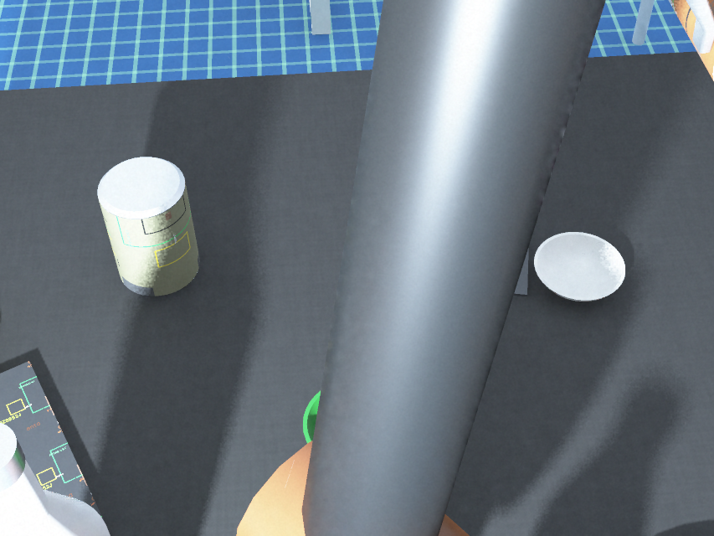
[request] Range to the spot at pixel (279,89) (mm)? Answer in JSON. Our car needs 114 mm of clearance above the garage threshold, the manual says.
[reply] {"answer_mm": 1141}
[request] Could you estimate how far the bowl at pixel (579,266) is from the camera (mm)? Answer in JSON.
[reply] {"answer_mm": 965}
